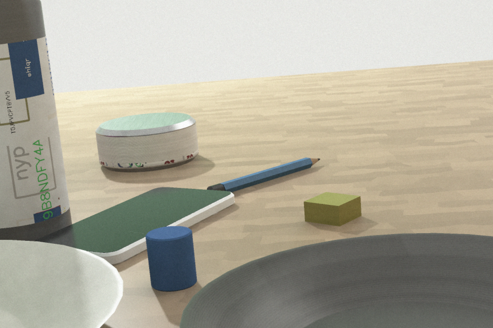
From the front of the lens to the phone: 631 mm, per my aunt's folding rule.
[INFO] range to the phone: 631 mm
